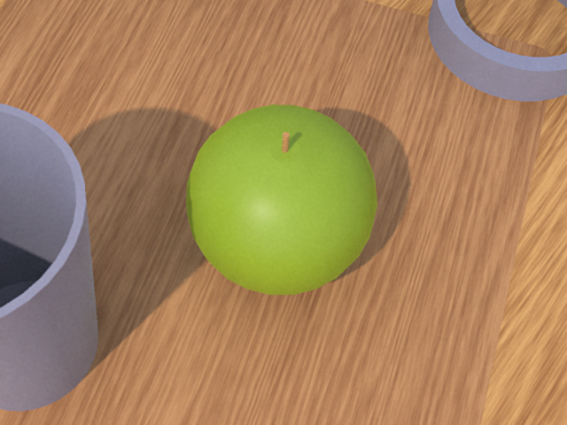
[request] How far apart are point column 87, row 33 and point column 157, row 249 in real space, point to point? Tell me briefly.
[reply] Just about 13.7 cm.
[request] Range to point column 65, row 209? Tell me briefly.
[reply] 30.7 cm from the camera.
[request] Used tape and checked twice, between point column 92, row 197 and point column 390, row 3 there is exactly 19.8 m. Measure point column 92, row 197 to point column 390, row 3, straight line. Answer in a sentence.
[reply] It looks closer to 19.8 cm, so I'd double-check that 19.8 m.
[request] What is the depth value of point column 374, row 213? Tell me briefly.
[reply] Roughly 34.5 cm.
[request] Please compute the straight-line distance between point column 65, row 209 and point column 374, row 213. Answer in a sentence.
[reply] It's about 12.4 cm.
